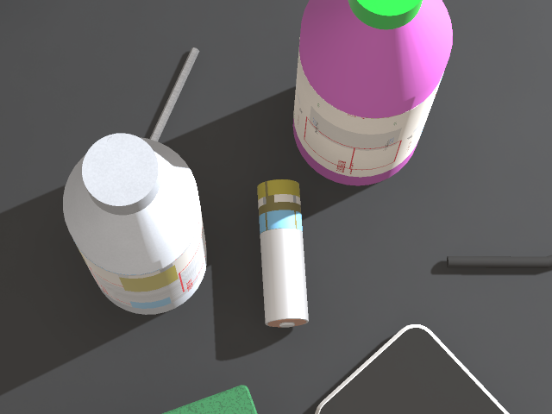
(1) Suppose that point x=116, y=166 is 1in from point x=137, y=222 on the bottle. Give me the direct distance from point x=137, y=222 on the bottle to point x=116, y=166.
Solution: 1in
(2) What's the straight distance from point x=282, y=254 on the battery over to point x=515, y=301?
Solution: It comes to 4.2in.
